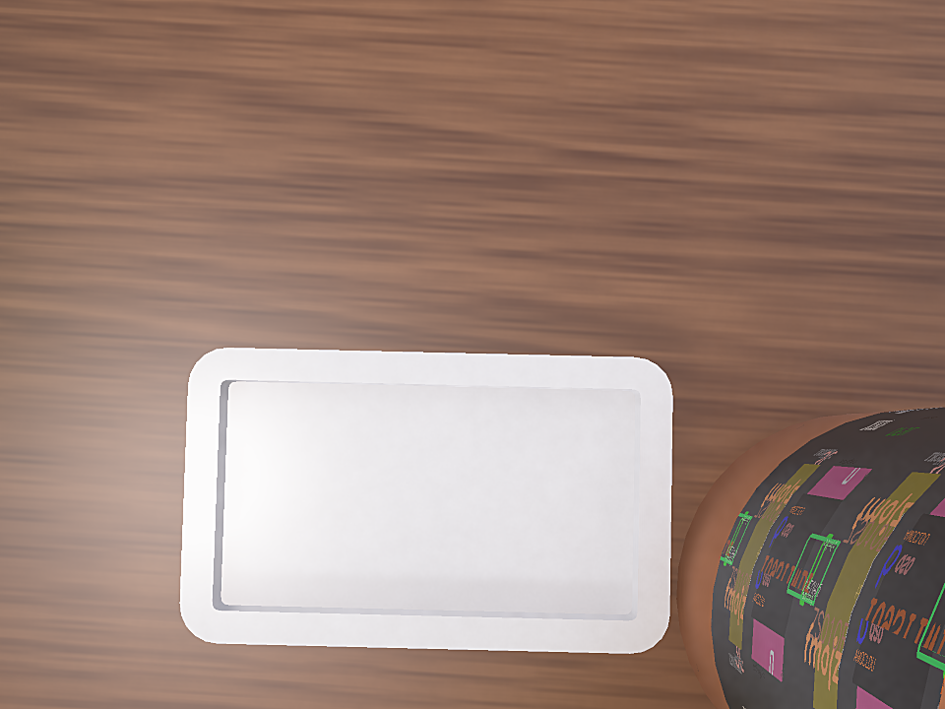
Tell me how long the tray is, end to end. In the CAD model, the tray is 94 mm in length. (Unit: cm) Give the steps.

Actual span = 9.4 cm, as given
There's nothing to calculate: the length is 9.4 cm.
